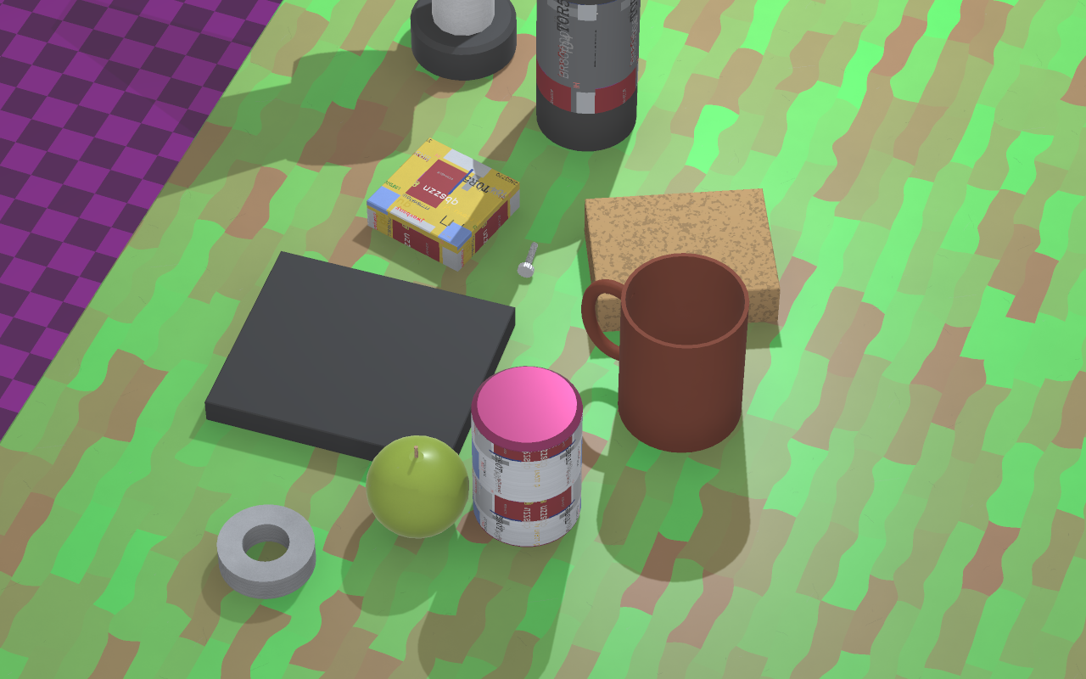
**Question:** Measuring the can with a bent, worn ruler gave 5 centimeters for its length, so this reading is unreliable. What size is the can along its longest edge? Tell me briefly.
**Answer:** About 13 centimeters.

